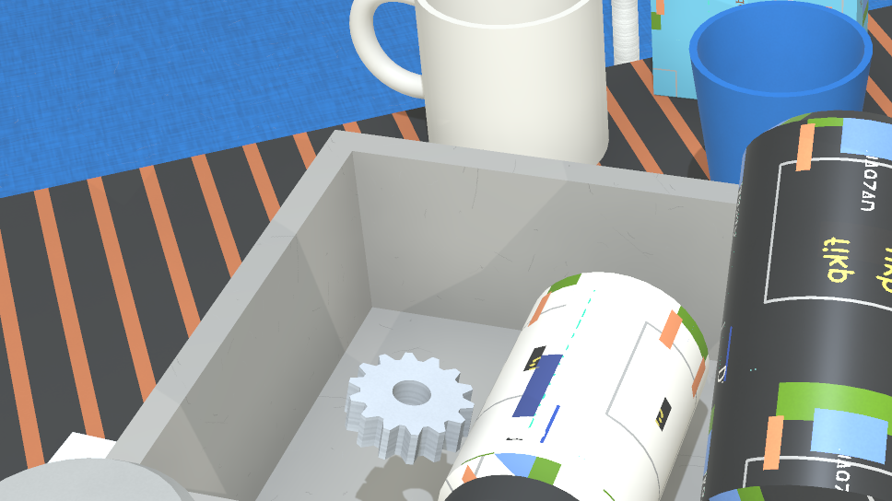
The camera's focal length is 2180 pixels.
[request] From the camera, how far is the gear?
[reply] ~0.683 metres
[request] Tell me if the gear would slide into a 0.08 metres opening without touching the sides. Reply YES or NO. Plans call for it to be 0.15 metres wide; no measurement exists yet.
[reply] YES
